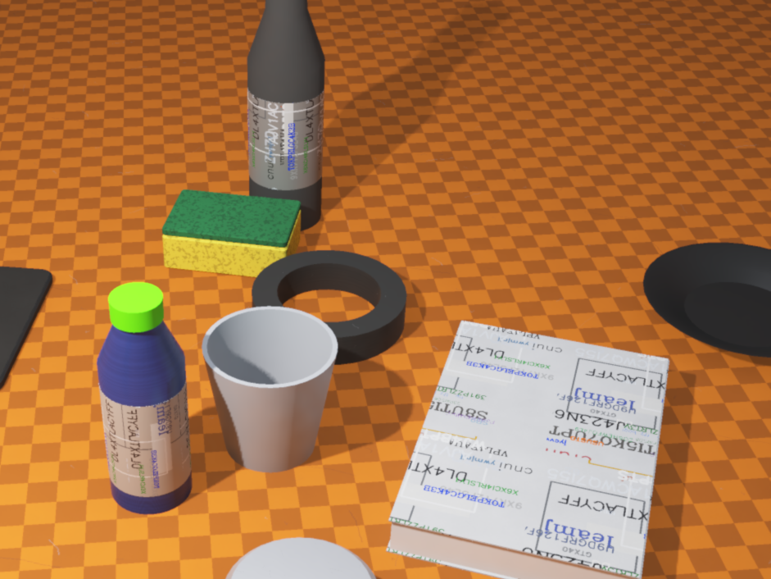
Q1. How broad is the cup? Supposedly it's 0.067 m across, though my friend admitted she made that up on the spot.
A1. 0.074 m.

